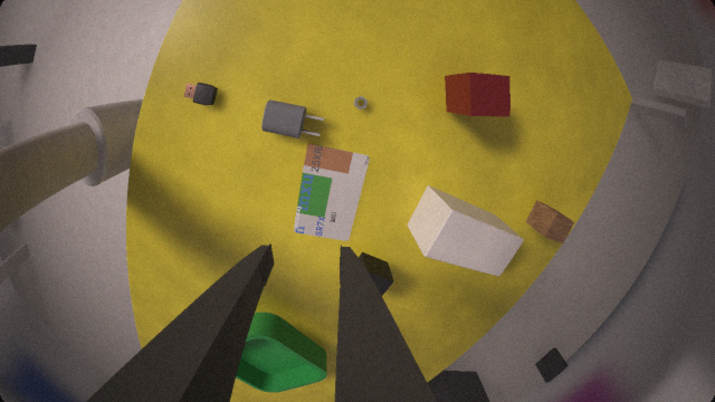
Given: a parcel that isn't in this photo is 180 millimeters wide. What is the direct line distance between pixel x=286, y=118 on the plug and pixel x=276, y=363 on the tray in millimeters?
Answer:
Roughly 351 millimeters in a straight line.
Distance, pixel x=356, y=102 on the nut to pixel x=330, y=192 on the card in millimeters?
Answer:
~82 millimeters
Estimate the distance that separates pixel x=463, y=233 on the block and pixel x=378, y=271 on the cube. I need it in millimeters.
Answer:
About 88 millimeters.
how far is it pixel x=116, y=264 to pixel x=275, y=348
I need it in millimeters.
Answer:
They're about 1623 millimeters apart.
